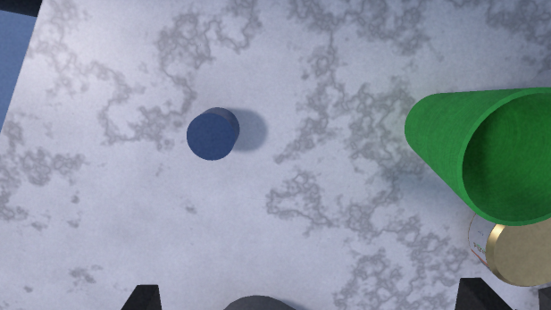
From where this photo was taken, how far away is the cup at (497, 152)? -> 244mm
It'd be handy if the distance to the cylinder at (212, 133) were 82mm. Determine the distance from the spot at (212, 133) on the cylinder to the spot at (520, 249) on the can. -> 276mm
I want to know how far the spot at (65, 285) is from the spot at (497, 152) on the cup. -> 407mm
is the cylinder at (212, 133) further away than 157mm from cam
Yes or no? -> yes
